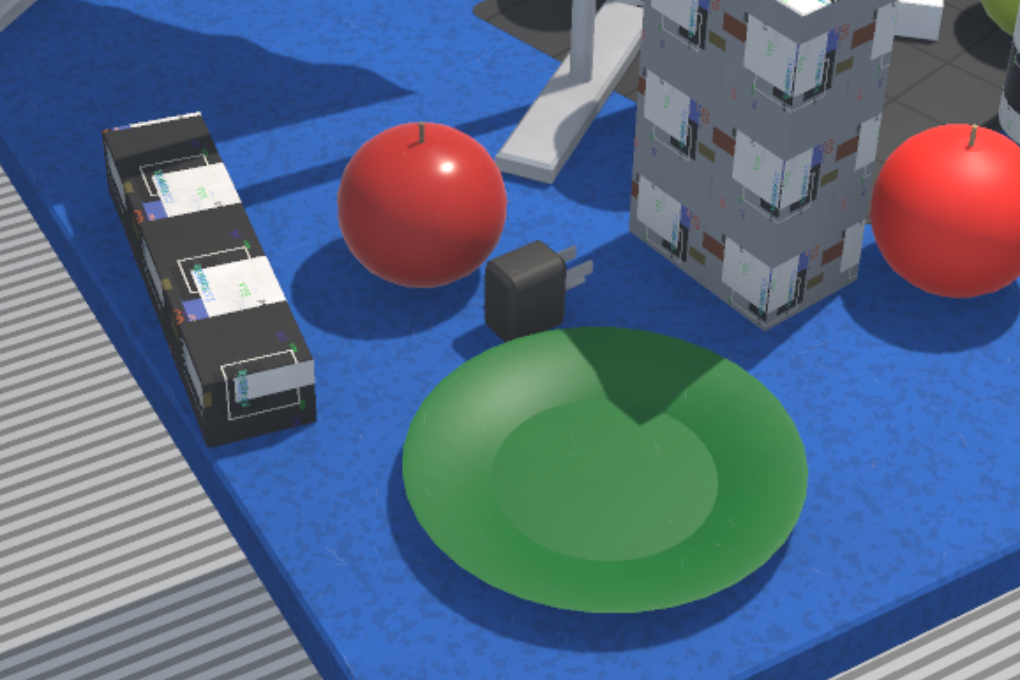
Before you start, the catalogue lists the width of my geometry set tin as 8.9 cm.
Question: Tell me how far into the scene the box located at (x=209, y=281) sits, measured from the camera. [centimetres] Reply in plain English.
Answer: Along the camera's viewing axis, the box located at (x=209, y=281) is 89 cm out.

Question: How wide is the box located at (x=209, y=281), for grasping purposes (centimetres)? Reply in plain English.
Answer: For the box located at (x=209, y=281), the width is 5.2 cm.

